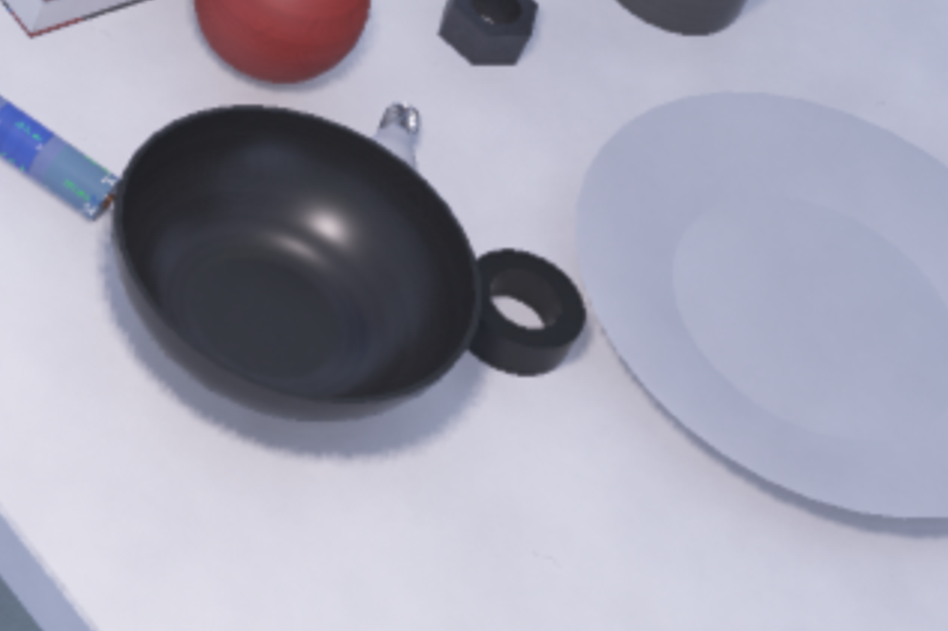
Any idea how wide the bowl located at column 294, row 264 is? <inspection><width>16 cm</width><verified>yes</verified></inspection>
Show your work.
Real span = 16.0 cm (given)
So the width is 16.0 cm.
